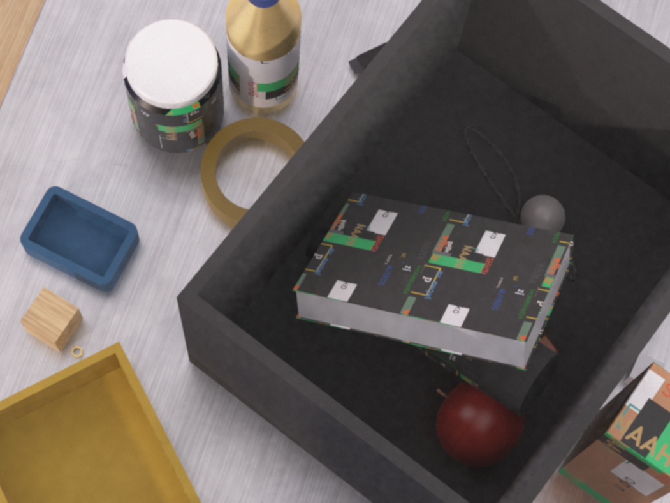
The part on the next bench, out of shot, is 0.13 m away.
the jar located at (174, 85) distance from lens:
1.31 m
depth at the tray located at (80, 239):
1.39 m
